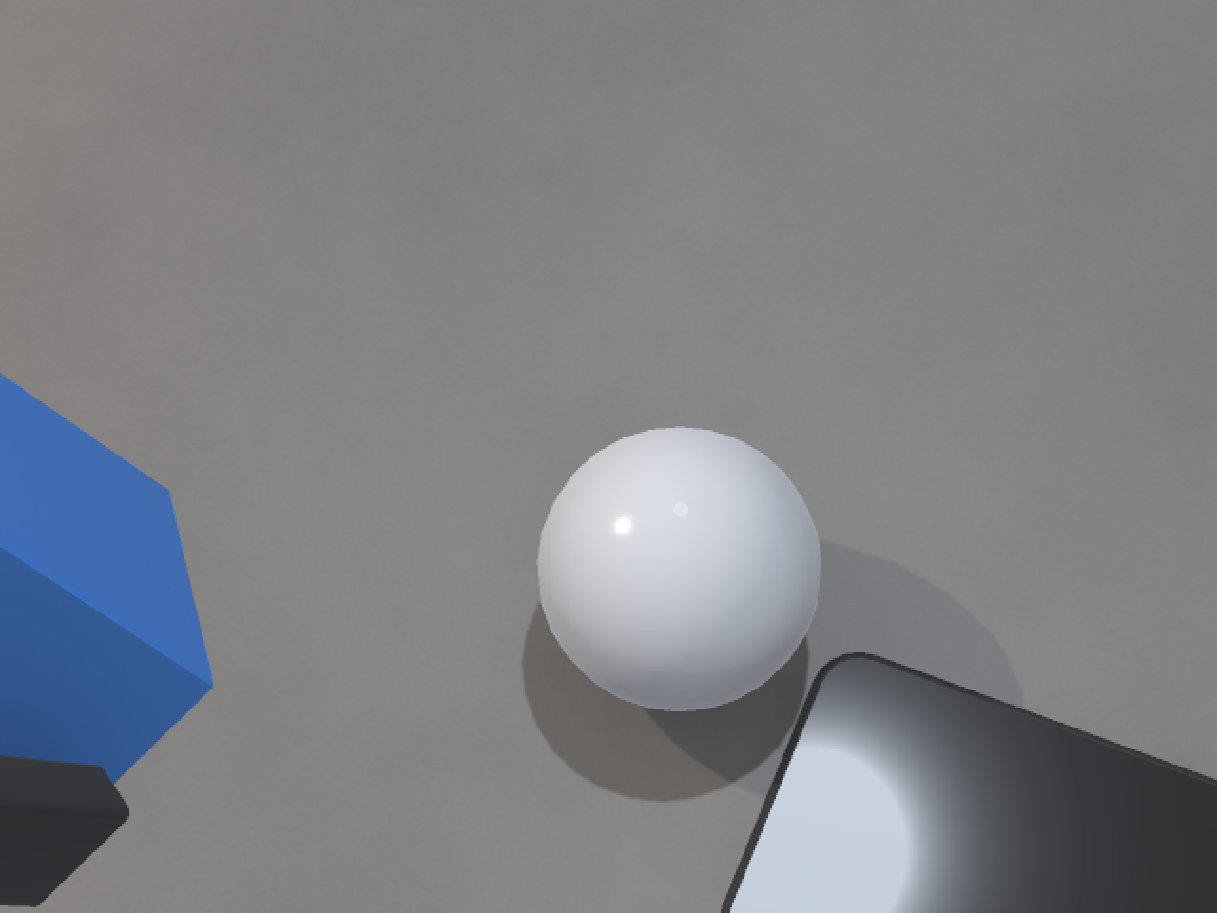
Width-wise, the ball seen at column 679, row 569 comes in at 6 centimetres.
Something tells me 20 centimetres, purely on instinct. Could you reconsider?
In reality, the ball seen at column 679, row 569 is 6 centimetres wide.
